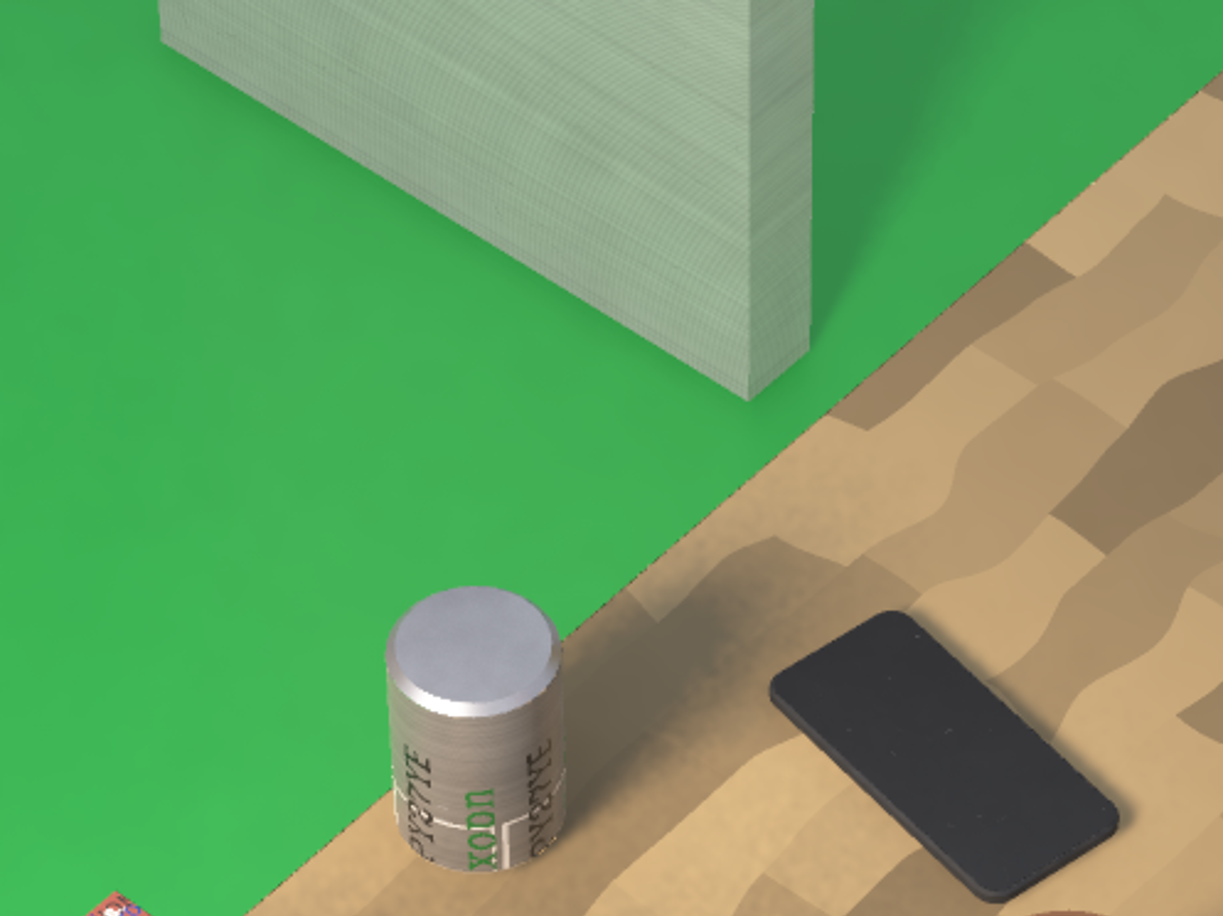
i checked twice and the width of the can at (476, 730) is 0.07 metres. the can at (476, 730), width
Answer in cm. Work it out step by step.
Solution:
Actual size = 7.0 cm, as given
No estimate is needed, so the answer is 7.0 cm.
